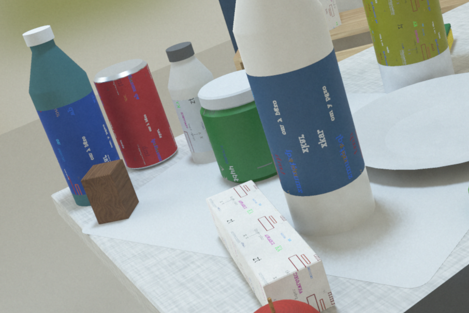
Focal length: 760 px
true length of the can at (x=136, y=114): 13 cm
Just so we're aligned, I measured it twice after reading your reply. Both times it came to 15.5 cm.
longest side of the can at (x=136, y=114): 15.5 cm
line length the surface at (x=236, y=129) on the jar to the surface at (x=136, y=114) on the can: 21.1 cm
